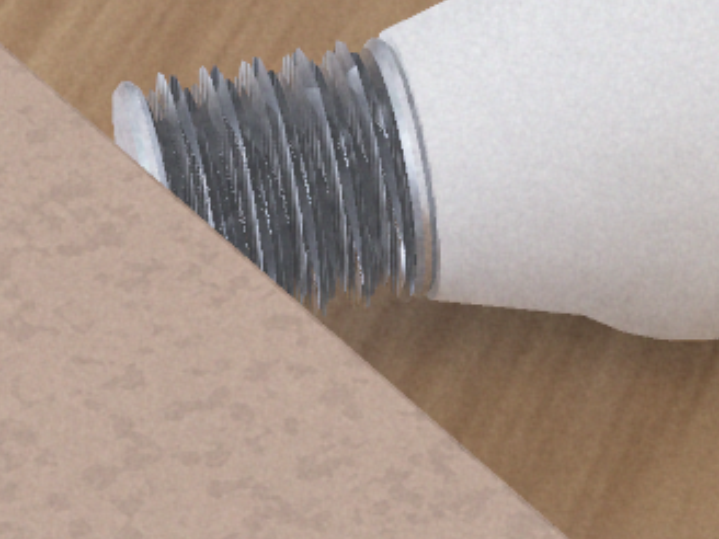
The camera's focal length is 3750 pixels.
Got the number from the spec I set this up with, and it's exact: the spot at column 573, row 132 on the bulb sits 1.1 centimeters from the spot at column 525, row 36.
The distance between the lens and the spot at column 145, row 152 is 35.8 centimeters.
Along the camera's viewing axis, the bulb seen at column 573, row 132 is 35.8 centimeters out.
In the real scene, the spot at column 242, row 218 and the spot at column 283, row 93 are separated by 1.3 centimeters, point to point.
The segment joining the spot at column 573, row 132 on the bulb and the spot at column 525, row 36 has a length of 1.1 centimeters.
